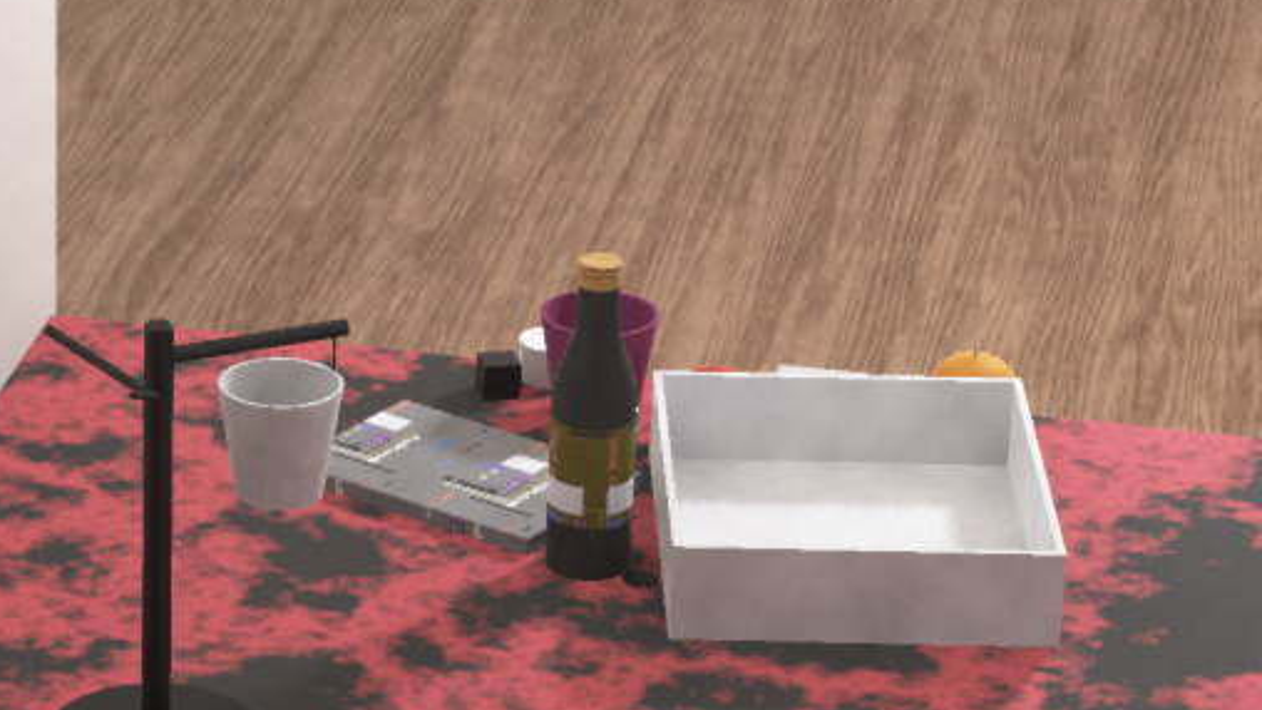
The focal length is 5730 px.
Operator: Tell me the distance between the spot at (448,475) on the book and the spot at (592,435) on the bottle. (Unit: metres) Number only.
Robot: 0.2
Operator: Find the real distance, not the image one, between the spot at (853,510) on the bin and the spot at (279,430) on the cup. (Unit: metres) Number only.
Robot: 0.62
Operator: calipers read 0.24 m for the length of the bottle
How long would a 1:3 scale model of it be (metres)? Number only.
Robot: 0.08
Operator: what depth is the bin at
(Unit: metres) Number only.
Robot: 4.18
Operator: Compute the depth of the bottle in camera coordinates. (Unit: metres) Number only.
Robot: 4.03
